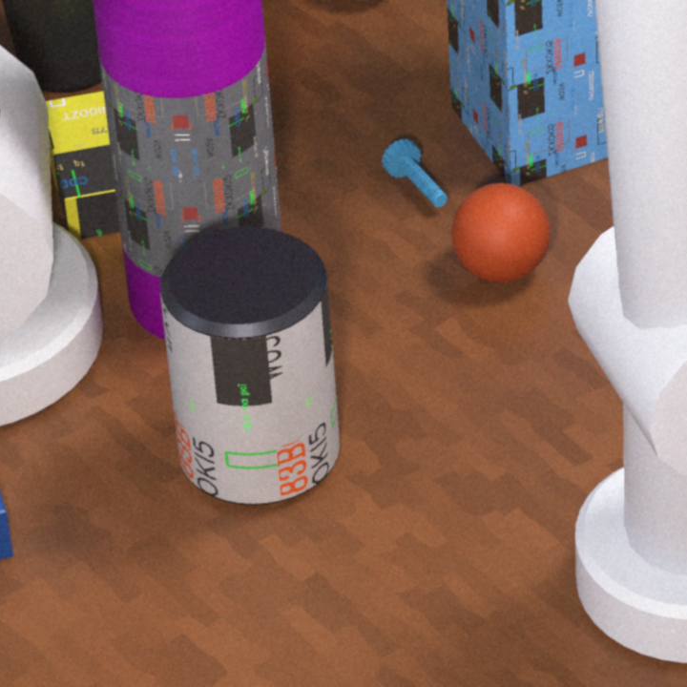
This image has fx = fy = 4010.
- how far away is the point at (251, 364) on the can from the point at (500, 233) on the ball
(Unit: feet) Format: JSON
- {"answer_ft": 0.6}
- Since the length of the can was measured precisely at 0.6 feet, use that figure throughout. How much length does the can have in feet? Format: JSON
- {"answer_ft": 0.6}
